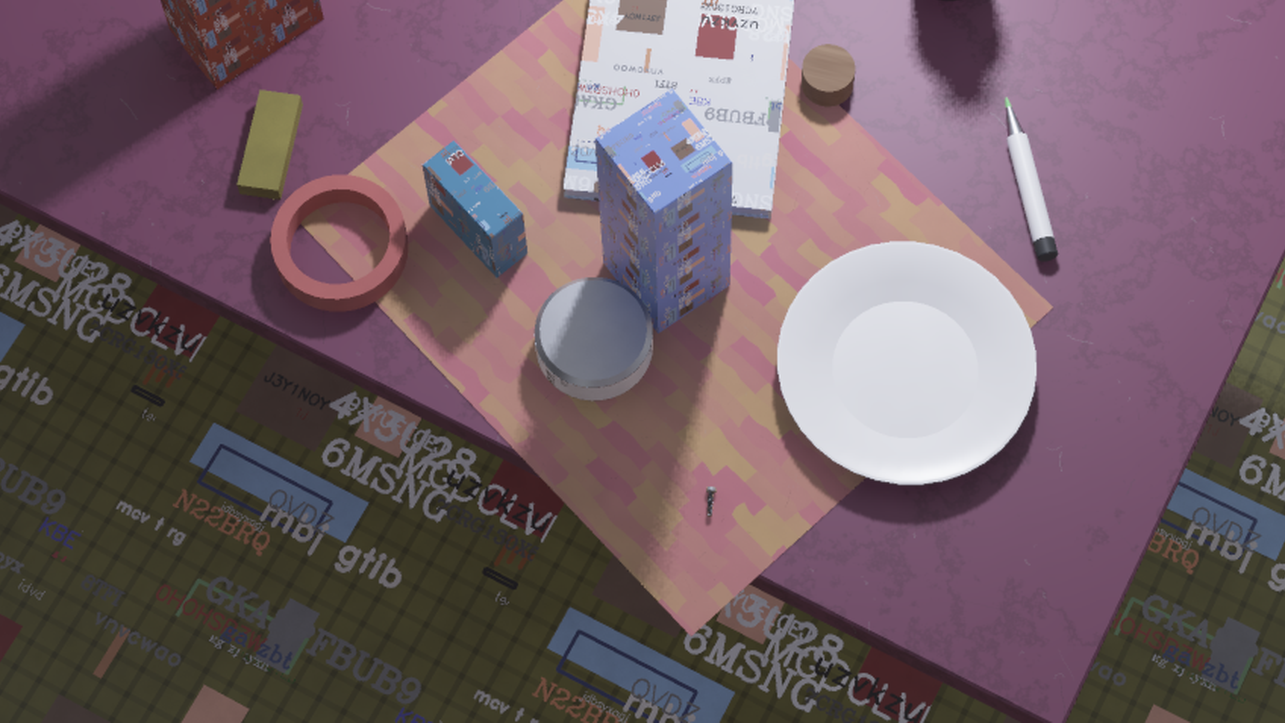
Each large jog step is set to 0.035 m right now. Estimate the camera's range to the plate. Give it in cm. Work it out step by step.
True span ≈ 18.5 cm
Edges: (778, 362), (1035, 362)
Span in pixels = 1035 − 778 = 257 px
Focal length ≈ 3150 px
Distance = focal length × true span / span in pixels = 3150 × 18.5 / 257 = 226.8 cm
